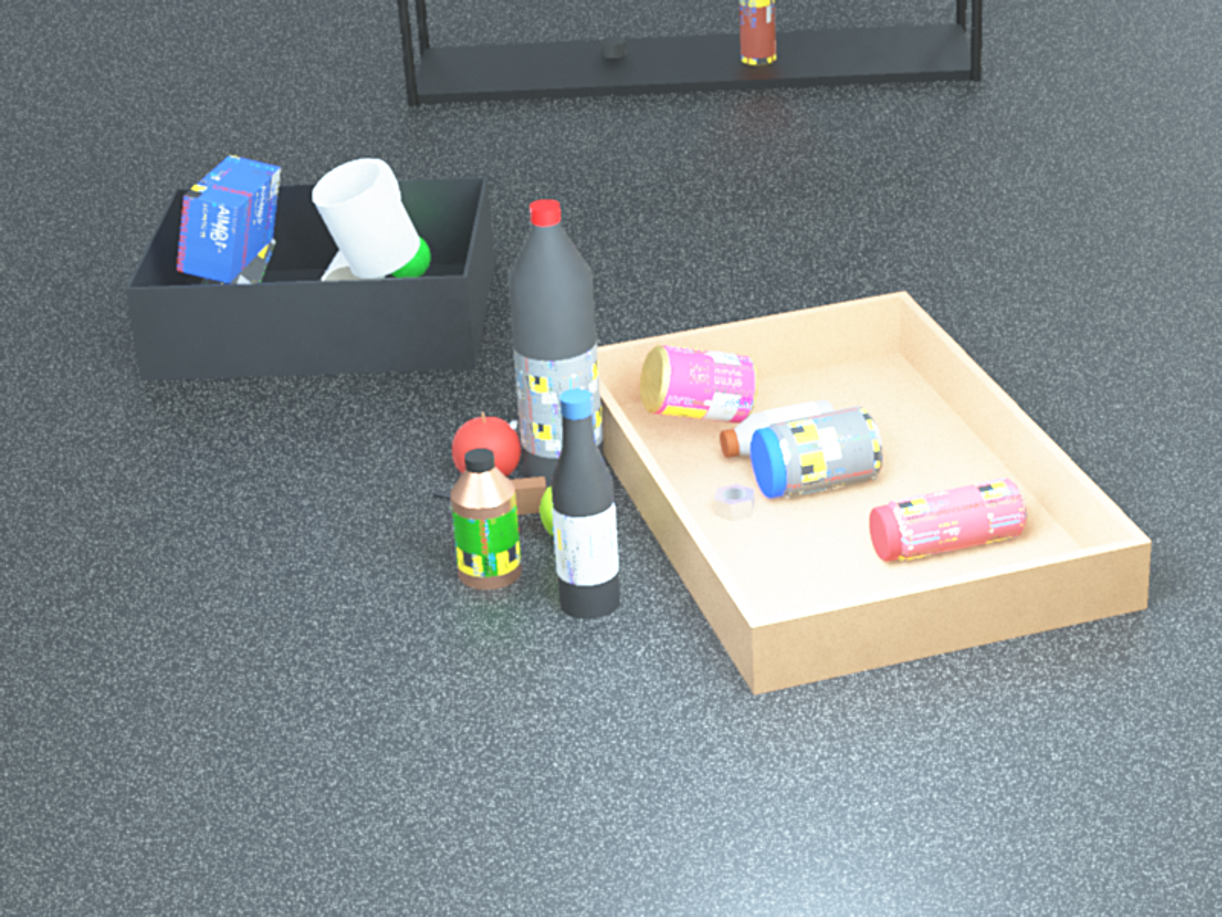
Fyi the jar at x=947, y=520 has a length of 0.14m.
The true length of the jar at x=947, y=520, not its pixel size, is 0.14m.
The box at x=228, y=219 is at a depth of 2.5m.
